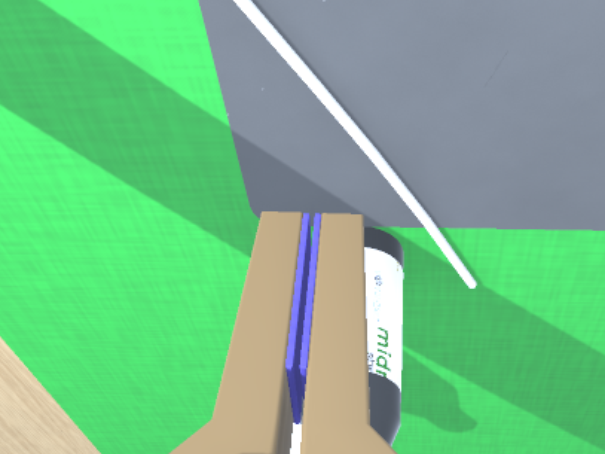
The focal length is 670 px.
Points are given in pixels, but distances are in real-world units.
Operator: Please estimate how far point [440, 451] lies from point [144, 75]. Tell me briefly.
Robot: Estimated: 0.453 m.
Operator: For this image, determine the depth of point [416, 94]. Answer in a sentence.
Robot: It's roughly 0.3 m from the lens.
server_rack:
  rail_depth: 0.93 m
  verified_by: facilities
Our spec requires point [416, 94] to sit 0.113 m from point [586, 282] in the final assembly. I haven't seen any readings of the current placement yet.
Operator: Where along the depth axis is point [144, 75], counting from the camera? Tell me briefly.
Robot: 0.313 m, roughly.
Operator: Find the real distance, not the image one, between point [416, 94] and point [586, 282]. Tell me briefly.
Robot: Roughly 0.181 m.
